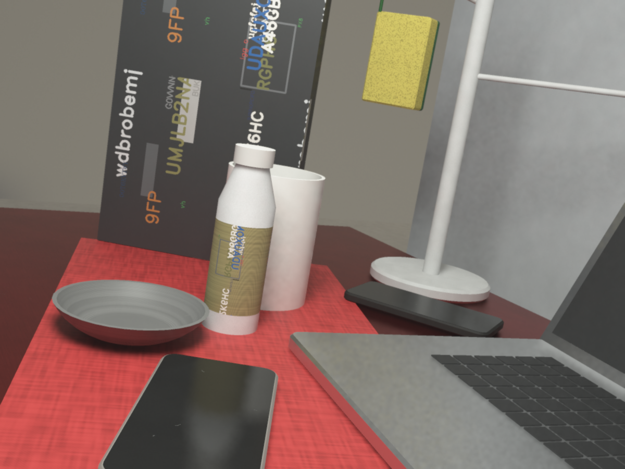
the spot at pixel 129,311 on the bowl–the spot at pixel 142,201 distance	22 centimeters
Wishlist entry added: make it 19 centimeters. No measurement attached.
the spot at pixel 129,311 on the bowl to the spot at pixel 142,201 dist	22 centimeters
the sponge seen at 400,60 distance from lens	83 centimeters
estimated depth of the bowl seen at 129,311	57 centimeters
